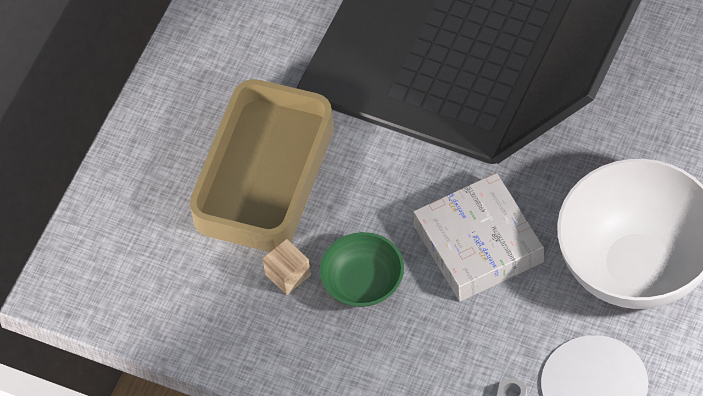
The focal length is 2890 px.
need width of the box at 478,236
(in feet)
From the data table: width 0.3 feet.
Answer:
0.3 feet wide.
